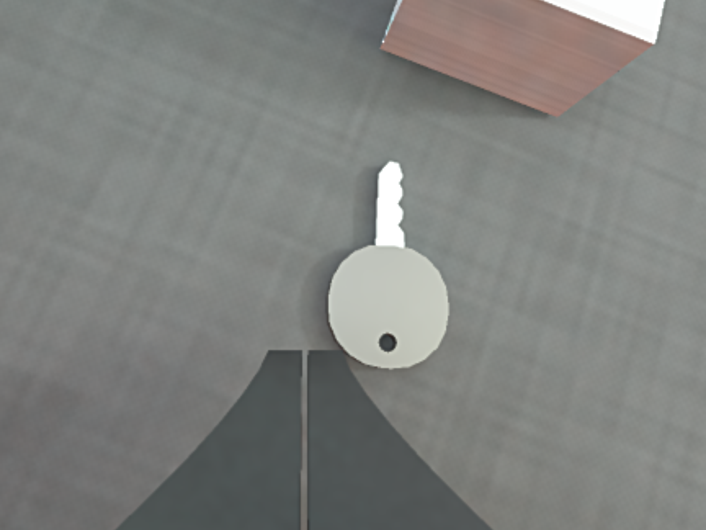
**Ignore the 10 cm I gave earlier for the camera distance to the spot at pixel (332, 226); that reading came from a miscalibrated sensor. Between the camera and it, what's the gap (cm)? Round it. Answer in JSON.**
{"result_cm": 14}

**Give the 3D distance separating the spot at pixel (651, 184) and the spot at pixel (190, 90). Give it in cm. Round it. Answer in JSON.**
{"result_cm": 12}

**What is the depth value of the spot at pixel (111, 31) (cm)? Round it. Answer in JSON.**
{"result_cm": 13}

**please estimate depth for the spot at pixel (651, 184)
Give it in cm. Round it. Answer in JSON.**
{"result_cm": 15}

